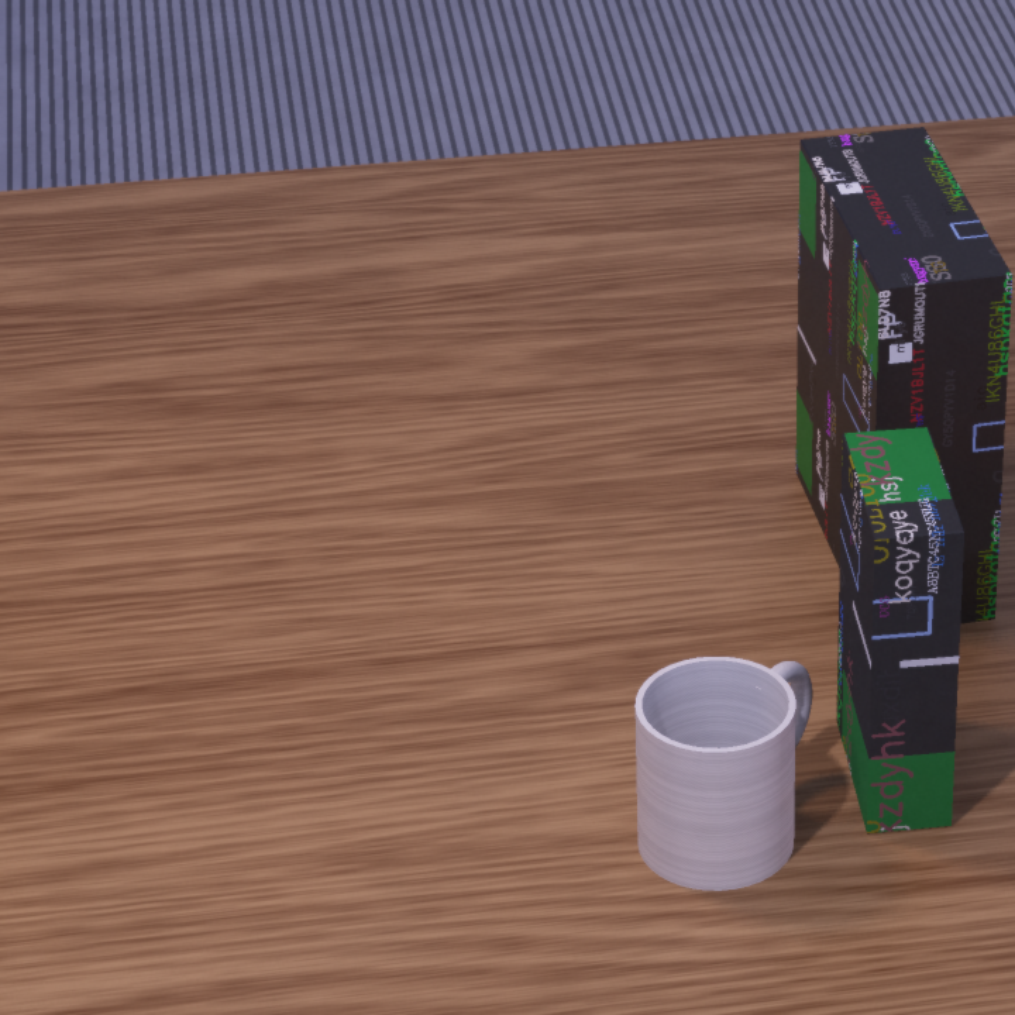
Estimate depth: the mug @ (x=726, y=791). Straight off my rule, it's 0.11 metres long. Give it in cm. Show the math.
Actual size = 11.0 cm (from the question)
Endpoints: (723, 657), (723, 890)
Size in the image = 890 - 657 = 233 px
Focal length ≈ 3510 px
Distance from the camera = focal length * actual size / size in the image = 3510 * 11.0 / 233 = 165.7 cm
